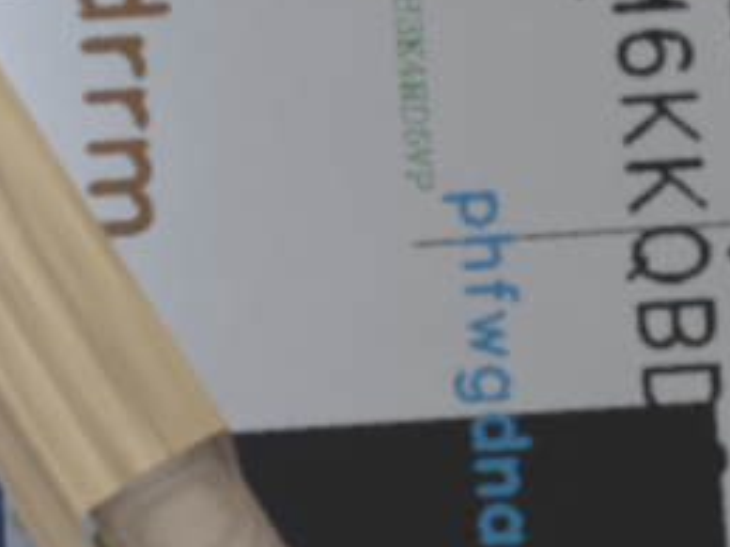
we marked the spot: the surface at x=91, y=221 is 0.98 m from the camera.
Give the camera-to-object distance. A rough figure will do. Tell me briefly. The range from the camera to the surface at x=91, y=221 is 0.98 m.
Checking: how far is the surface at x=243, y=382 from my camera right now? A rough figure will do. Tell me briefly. Relative to the camera, the surface at x=243, y=382 sits at a depth of 1.29 m.
